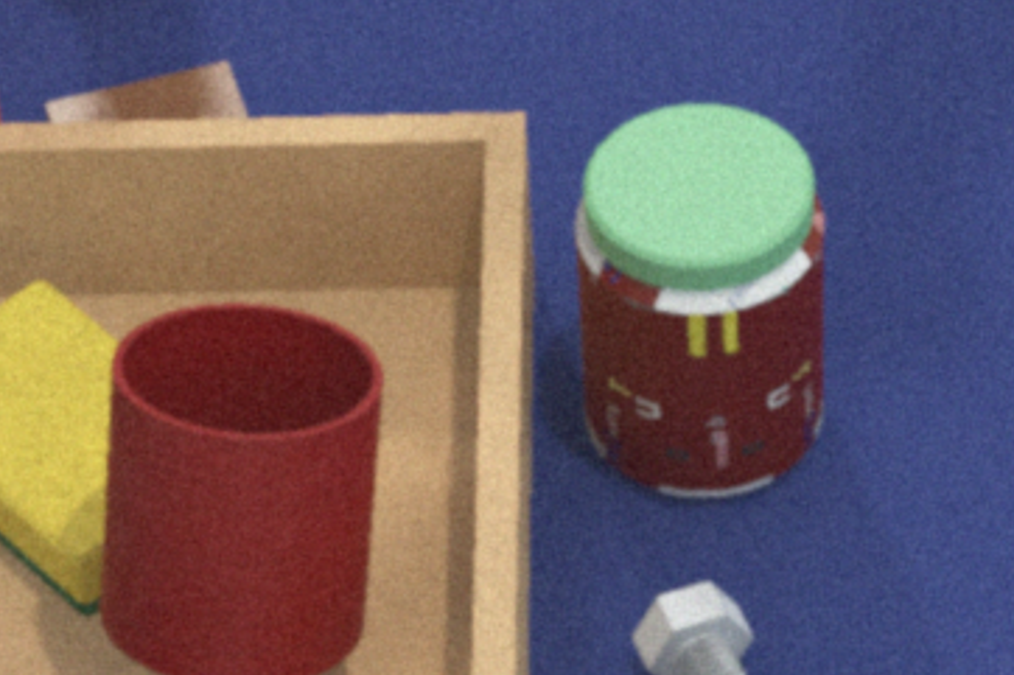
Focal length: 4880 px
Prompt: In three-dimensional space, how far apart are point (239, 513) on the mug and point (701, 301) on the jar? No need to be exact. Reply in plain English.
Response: About 18 centimeters.

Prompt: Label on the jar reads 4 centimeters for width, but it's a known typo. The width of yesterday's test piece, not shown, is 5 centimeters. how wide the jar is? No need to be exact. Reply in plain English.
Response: That'd be about 8 centimeters.

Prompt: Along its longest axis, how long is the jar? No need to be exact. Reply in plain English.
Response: Somewhere around 13 centimeters.

